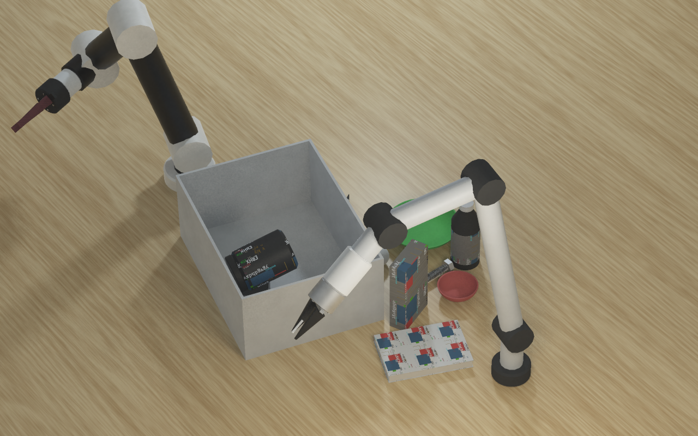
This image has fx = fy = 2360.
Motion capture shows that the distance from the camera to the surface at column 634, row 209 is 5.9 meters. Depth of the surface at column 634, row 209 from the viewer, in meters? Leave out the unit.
5.9
